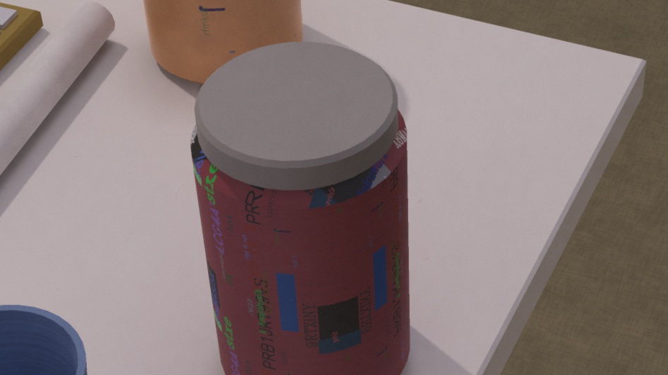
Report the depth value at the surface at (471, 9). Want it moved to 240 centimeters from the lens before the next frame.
Estimated at 205.7 centimeters.

